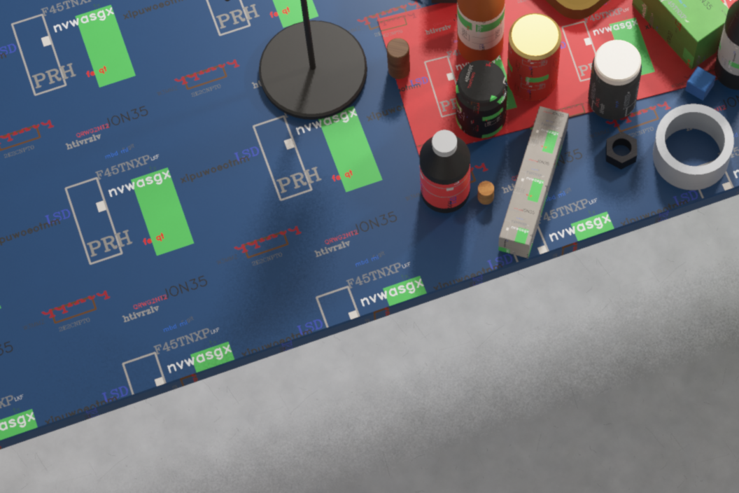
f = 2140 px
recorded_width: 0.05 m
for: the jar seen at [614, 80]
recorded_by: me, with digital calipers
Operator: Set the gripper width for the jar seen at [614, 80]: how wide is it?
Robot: 0.05 m
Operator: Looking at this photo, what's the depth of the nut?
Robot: ~2.24 m
